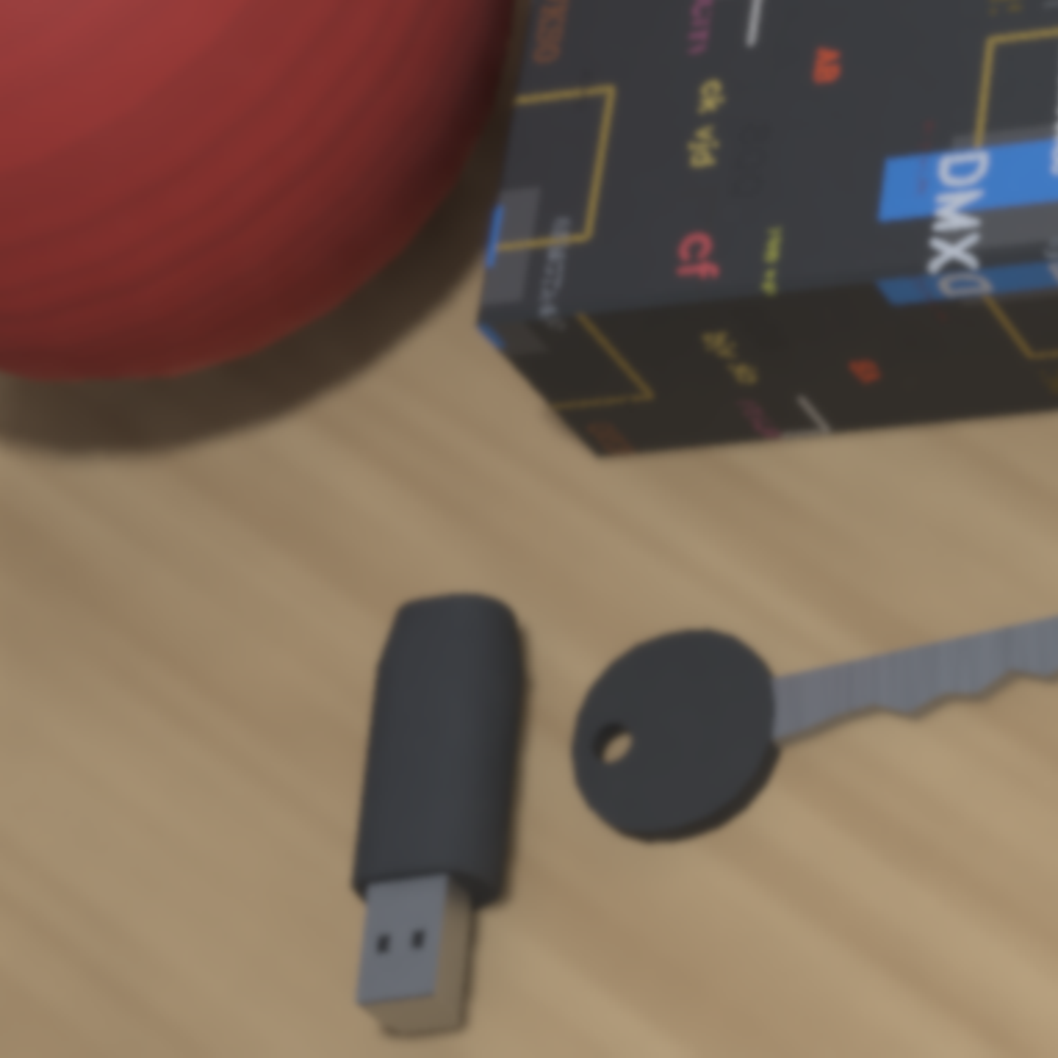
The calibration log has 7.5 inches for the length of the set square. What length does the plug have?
1.6 inches.
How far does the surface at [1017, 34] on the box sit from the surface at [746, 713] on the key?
2.7 inches.
